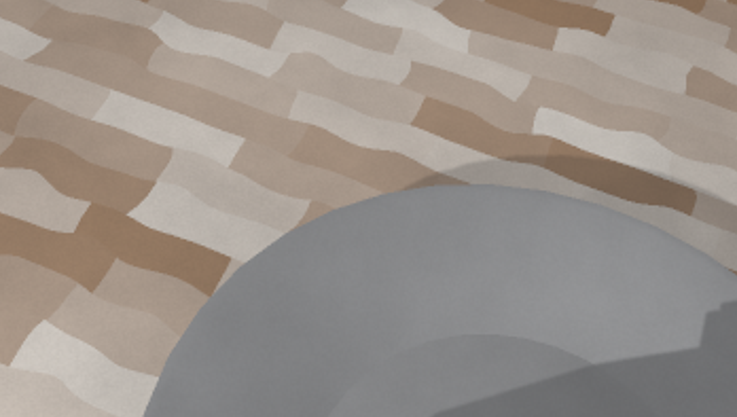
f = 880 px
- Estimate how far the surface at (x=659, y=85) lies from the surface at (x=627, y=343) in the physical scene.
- 11 cm
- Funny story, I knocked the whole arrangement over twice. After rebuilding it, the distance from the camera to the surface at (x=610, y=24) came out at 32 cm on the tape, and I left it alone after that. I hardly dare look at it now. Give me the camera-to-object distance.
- 32 cm
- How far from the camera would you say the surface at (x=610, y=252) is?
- 24 cm
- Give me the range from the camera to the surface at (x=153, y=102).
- 27 cm
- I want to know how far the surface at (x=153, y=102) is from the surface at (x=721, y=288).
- 17 cm
